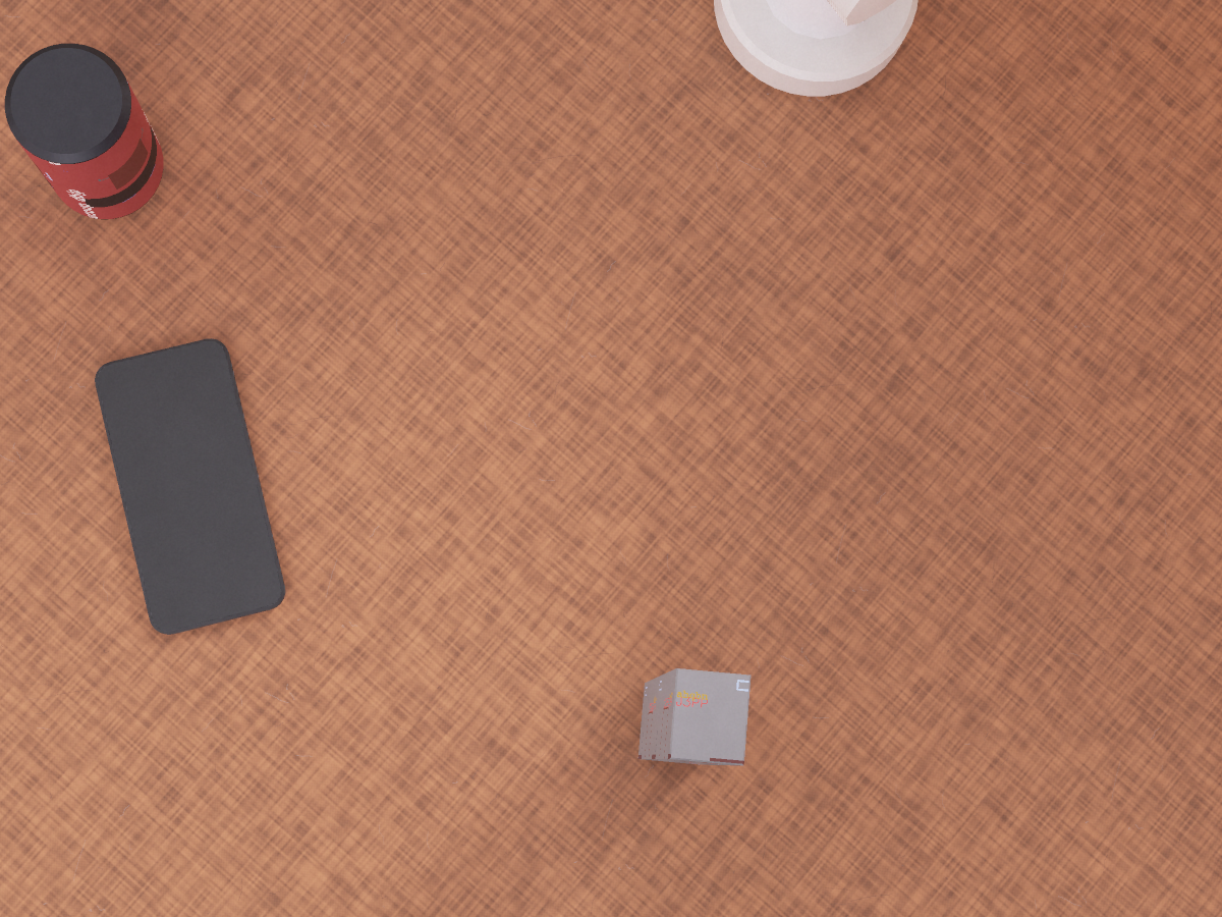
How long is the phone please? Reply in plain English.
The span of the phone along its longest direction is 16.1 centimeters.

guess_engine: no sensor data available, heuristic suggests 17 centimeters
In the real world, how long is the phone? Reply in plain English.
The longest visible dimension of the phone is 16.1 centimeters.

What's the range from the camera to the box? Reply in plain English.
In camera coordinates, the box has a depth of 98.9 centimeters.

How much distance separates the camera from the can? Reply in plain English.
Along the camera's viewing axis, the can is 108.6 centimeters out.

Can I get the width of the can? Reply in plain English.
Width-wise, the can comes in at 6.3 centimeters.

